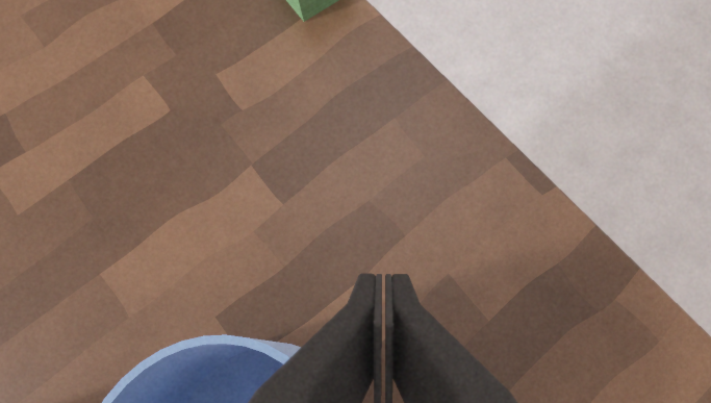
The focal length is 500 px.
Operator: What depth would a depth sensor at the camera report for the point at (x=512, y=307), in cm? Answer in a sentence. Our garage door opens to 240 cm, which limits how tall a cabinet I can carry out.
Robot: I'd say 25.9 cm.
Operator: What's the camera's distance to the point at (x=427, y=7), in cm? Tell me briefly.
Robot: Close to 108.7 cm.
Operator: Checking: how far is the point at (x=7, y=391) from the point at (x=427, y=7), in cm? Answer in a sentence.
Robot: The distance is about 103.1 cm.
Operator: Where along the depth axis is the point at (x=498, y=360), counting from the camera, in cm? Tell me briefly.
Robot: About 25.2 cm.
